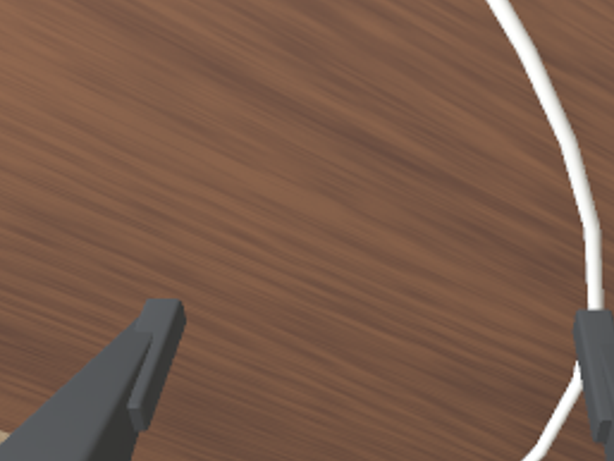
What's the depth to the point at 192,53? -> Approx. 0.233 metres
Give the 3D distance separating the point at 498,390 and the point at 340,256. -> Approx. 0.088 metres
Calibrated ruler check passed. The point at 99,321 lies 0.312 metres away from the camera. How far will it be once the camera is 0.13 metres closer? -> 0.182 metres
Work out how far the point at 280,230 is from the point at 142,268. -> Approx. 0.054 metres
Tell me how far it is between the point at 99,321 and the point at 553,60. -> Approx. 0.191 metres
